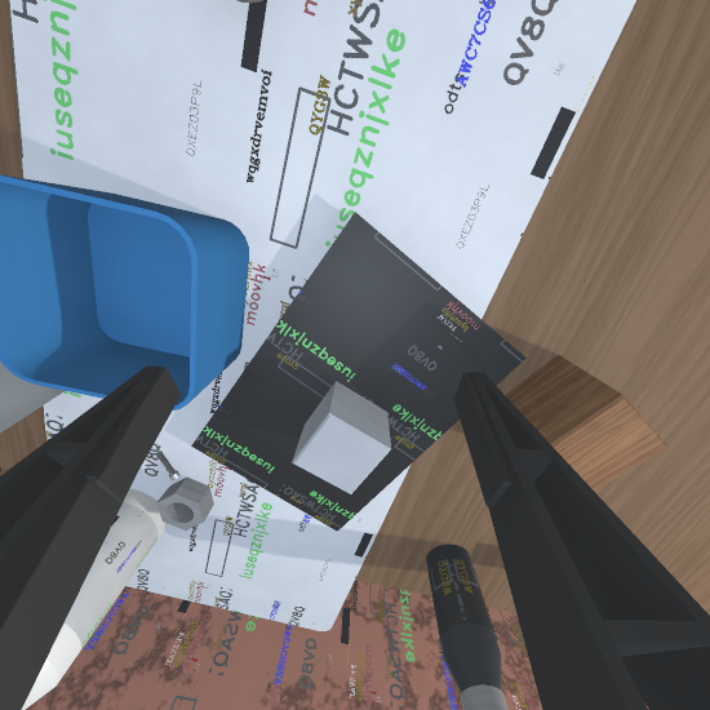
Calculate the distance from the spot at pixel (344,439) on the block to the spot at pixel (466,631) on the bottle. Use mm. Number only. 193
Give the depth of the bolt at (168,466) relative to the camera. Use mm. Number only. 272
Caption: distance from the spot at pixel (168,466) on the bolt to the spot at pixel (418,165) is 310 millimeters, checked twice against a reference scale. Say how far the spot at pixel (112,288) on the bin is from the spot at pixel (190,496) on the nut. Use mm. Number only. 182
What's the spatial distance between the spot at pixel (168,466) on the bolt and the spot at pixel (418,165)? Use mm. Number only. 310
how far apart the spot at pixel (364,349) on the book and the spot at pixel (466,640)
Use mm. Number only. 236
